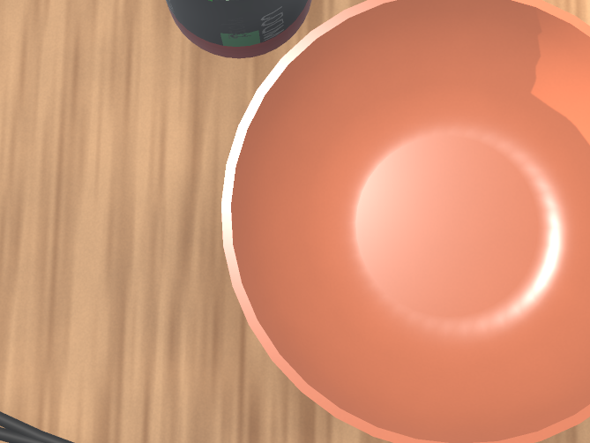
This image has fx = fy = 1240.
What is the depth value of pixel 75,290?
42 cm.
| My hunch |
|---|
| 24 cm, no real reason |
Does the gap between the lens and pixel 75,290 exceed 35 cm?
Yep.
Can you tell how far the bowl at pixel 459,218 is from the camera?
41 cm.
